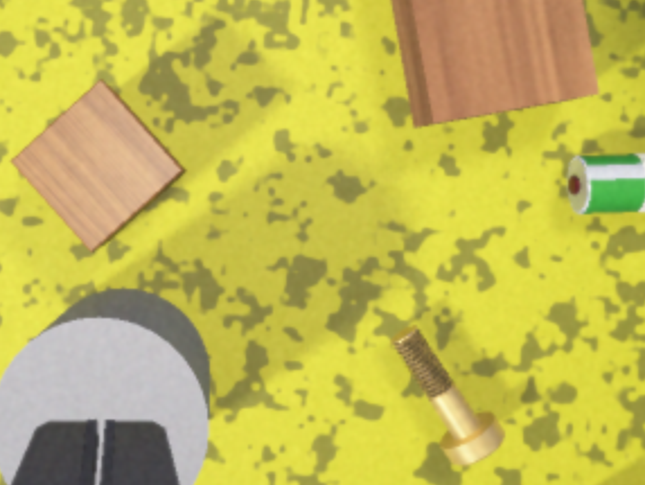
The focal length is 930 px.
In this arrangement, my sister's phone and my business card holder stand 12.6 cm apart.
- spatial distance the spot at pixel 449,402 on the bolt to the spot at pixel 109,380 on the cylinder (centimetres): 8.9
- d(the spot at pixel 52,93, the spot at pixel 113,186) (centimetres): 4.2
